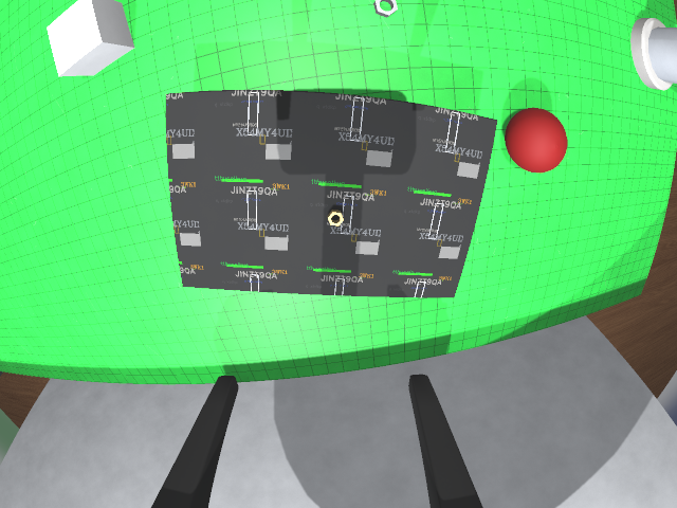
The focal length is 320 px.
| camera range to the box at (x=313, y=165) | 0.204 m |
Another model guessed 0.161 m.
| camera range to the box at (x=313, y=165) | 0.204 m |
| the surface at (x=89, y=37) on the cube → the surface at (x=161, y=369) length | 0.38 m |
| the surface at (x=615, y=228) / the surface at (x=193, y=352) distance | 0.553 m |
